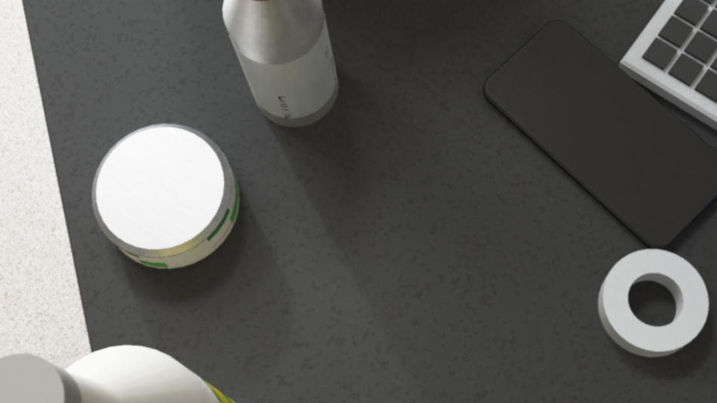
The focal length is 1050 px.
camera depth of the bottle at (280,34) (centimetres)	57
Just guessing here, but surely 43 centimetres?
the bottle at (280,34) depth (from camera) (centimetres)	57
